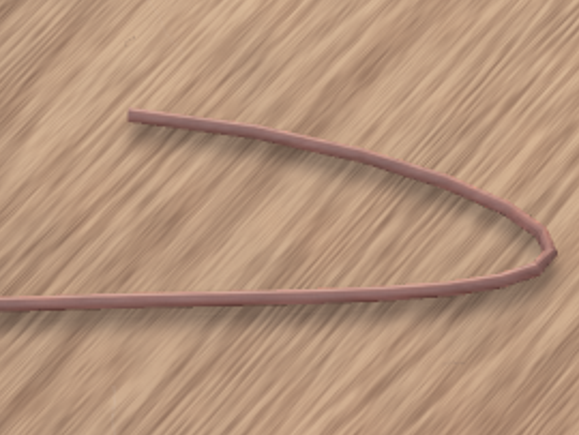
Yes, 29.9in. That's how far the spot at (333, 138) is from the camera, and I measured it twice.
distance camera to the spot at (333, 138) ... 29.9in
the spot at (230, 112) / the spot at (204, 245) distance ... 1.3in
